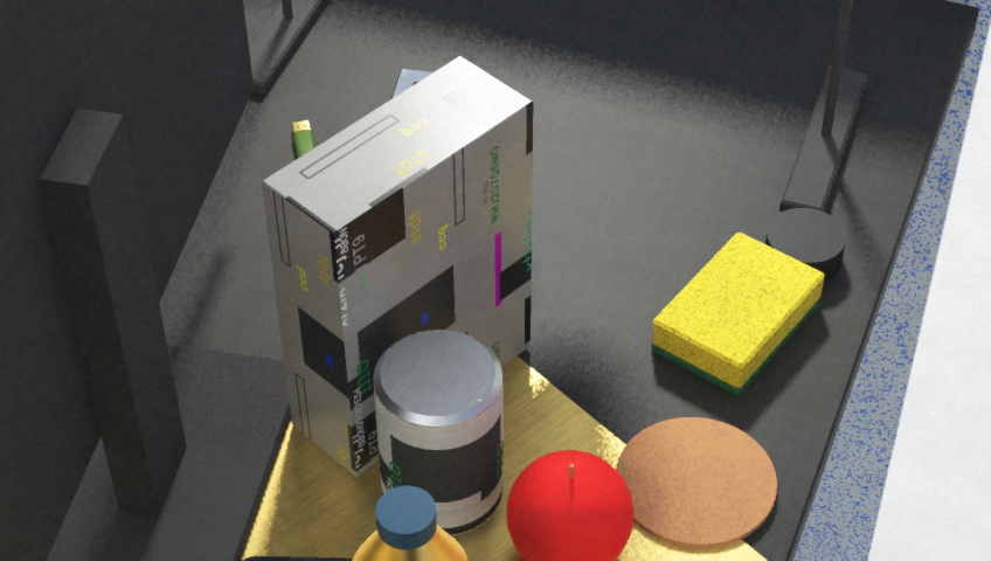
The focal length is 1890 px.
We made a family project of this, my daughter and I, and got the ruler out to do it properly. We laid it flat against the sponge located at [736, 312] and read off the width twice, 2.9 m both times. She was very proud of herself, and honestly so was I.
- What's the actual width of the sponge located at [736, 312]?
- 2.9 m can't be right. It looks like about 2.9 inches.
